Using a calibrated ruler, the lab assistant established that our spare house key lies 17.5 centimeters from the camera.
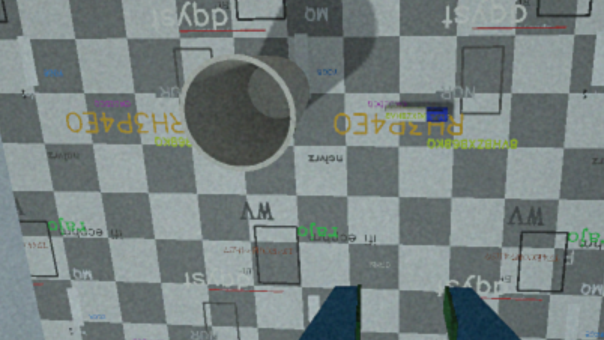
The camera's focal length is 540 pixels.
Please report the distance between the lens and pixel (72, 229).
Roughly 46.7 centimeters from the viewpoint.
